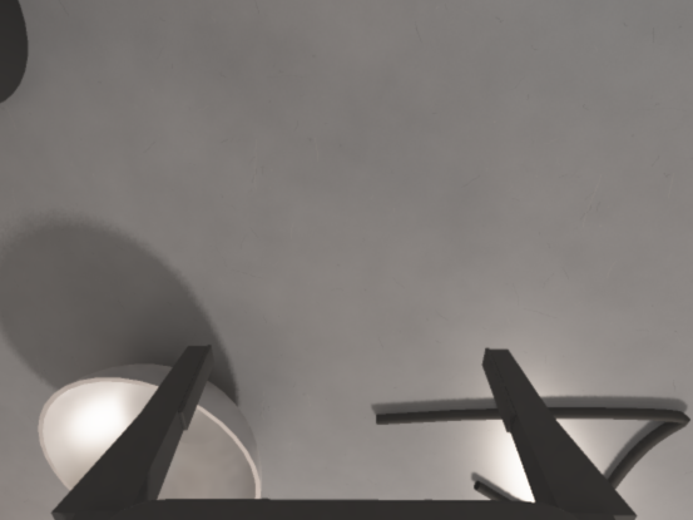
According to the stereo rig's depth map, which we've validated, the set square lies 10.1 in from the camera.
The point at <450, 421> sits 11 in from the camera.
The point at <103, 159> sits 9.3 in from the camera.
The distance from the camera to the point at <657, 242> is 8.2 in.
